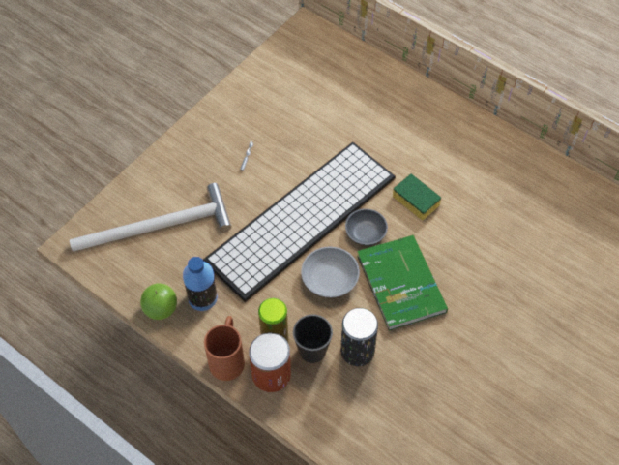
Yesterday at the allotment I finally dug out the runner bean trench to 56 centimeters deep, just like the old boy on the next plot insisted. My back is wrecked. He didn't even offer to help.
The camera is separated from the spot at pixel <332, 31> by 227 centimeters.
